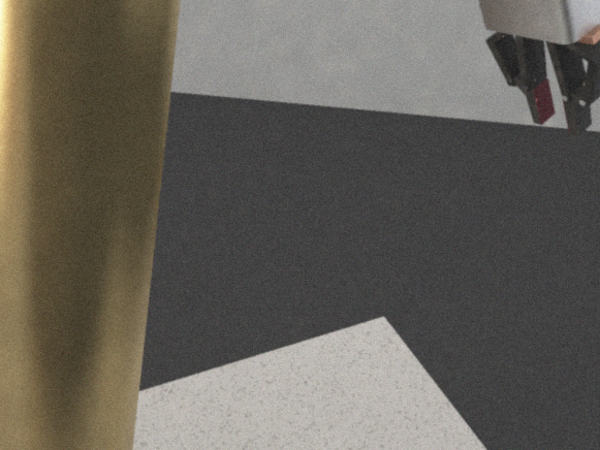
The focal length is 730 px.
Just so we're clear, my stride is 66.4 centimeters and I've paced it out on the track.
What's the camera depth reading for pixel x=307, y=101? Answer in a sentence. The distance from the camera to pixel x=307, y=101 is 313.9 centimeters.
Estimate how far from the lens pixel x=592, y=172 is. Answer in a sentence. Pixel x=592, y=172 sits 277 centimeters from the camera.
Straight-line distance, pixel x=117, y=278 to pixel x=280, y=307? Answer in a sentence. The vector from pixel x=117, y=278 to pixel x=280, y=307 has a length of 182.6 centimeters.
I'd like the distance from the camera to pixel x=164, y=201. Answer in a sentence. The z-distance from the camera to pixel x=164, y=201 is 252.3 centimeters.
